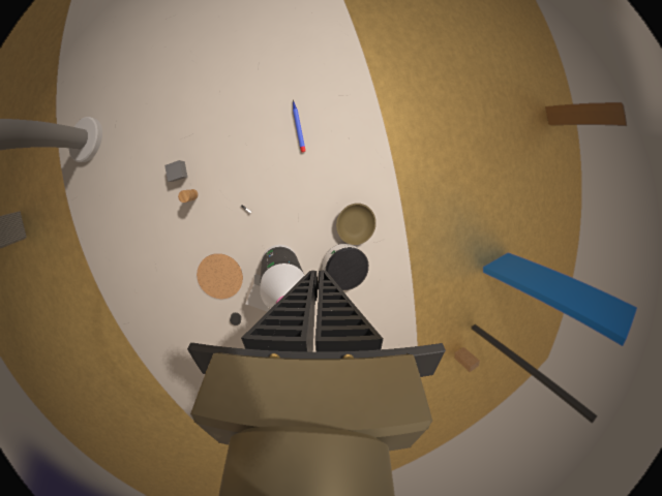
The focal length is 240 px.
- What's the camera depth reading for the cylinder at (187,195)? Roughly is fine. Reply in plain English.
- I'd estimate 32 cm.
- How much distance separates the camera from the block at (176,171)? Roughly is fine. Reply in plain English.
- I'd estimate 32 cm.
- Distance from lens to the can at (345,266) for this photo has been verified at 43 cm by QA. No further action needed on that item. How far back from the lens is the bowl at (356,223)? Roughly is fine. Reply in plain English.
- That's 45 cm.
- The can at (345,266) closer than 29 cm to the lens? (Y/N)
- N.
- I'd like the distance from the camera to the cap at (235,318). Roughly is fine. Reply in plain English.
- Depth: 42 cm.
